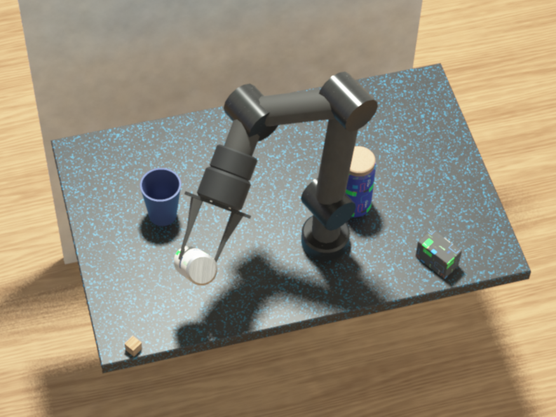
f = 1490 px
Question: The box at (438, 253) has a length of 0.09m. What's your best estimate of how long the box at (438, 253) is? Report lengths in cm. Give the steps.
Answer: Real size ≈ 9.0 cm (given)
Answer: 9.0 cm
